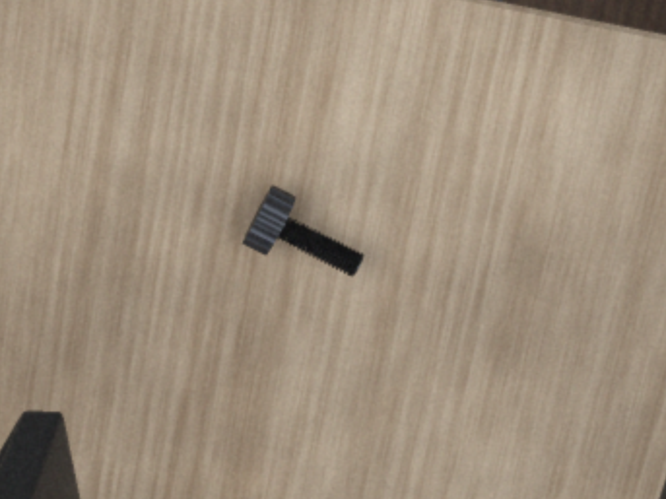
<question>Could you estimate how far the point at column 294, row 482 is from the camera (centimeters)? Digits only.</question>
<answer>26</answer>
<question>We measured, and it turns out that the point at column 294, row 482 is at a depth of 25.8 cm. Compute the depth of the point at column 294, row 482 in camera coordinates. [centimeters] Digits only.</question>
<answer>25.8</answer>
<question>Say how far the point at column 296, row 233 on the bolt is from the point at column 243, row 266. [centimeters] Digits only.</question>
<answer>2.3</answer>
